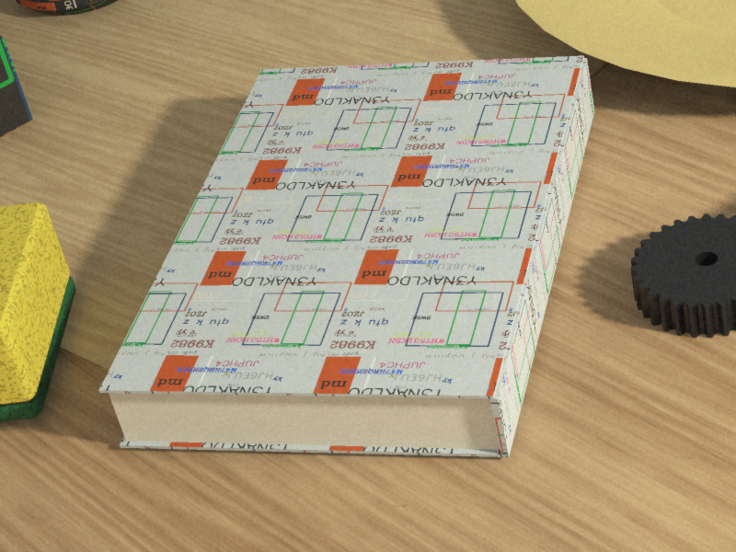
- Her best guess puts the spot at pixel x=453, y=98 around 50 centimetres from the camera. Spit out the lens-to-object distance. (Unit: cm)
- I'd estimate 62.5 centimetres.
